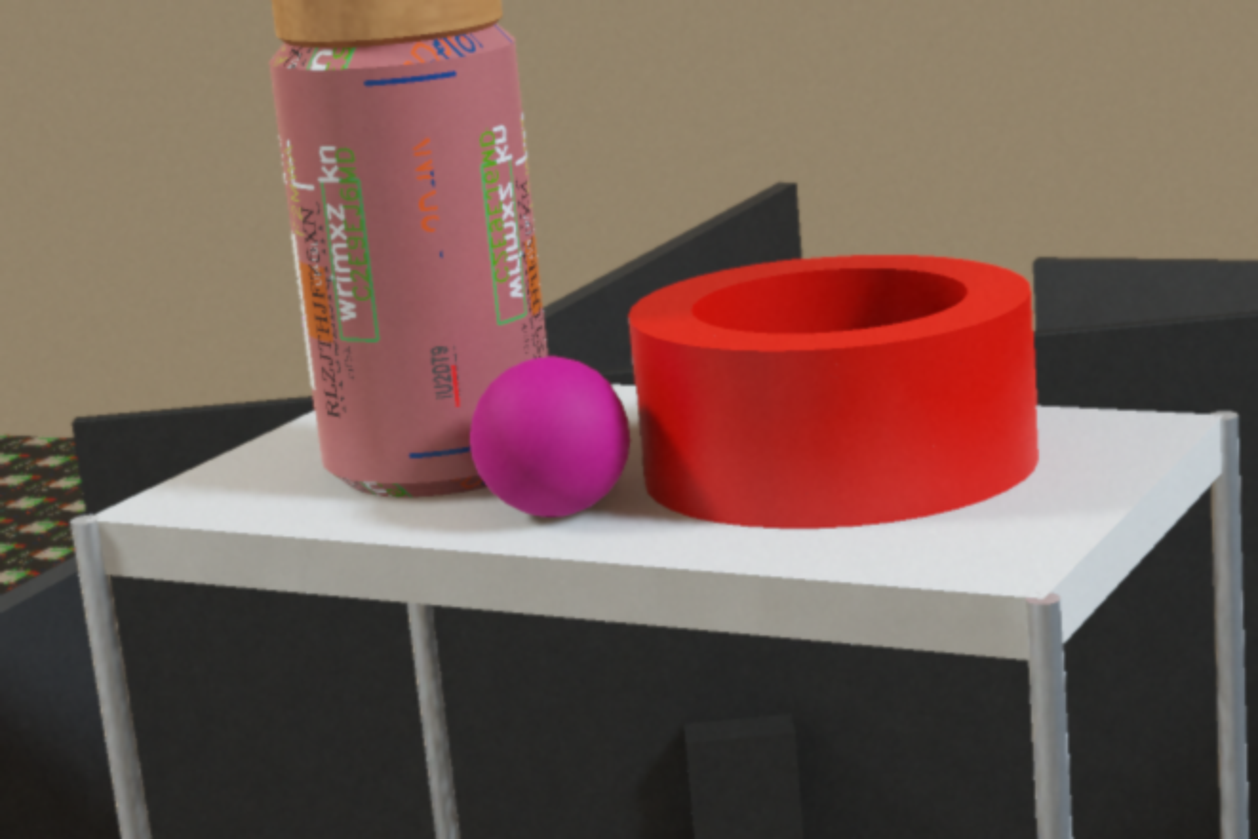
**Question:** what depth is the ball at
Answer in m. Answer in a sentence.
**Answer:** It's about 0.673 m away.

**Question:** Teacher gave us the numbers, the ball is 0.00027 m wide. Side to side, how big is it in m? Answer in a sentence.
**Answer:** About 0.041 m, going by the photo. Is 0.00027 m a typo?

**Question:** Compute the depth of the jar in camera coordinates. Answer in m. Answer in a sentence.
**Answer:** It's 0.696 m away.

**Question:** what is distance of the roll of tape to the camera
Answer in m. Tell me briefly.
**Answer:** Approximately 0.66 m.

